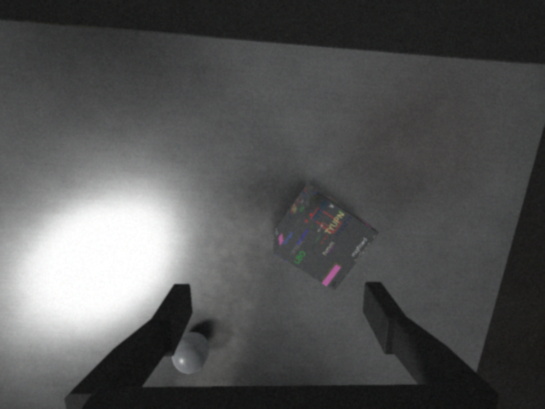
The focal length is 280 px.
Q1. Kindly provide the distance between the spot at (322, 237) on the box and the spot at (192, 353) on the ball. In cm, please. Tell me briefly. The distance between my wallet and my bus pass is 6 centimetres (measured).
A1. approx 18 centimetres

